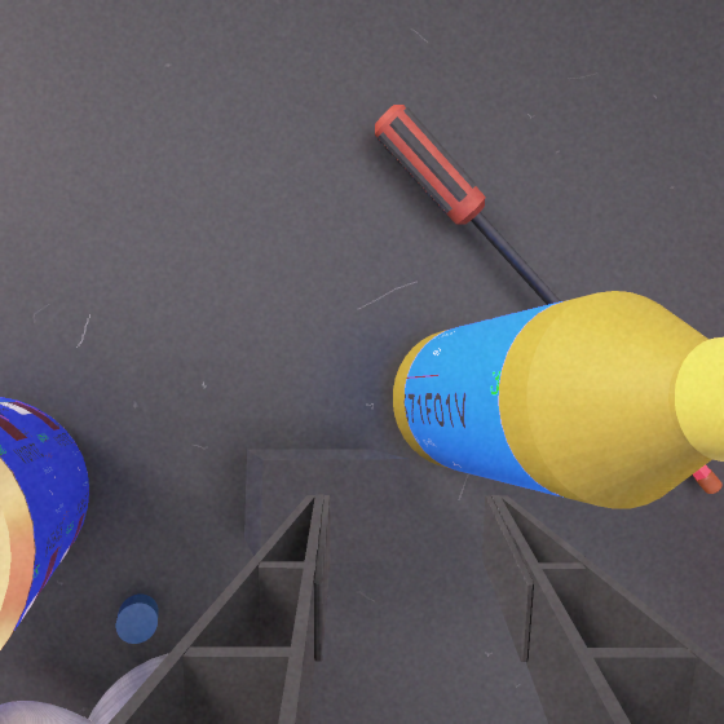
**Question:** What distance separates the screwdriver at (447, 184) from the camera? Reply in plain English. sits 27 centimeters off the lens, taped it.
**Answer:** 27 centimeters.

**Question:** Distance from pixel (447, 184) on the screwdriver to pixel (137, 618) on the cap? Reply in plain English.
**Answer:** It comes to 21.2 centimeters.

